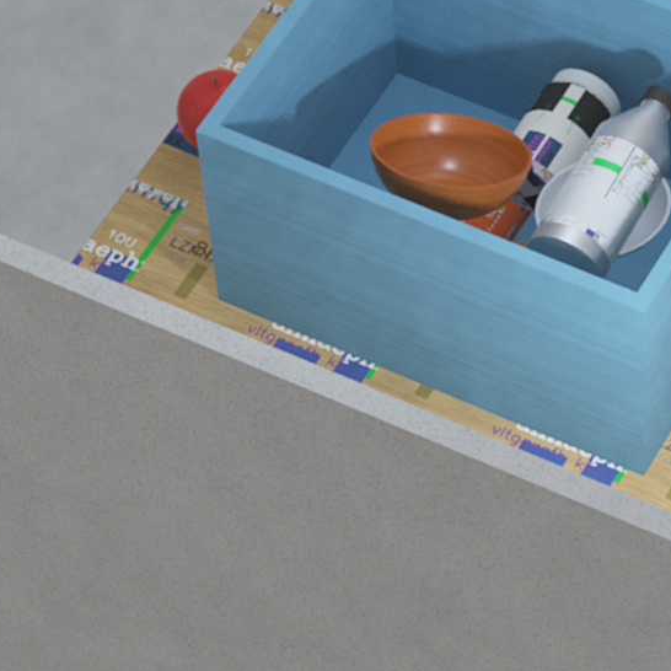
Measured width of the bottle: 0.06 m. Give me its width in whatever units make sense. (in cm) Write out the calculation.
True span ≈ 6.0 cm (from the question)
So the width is 6.0 cm.
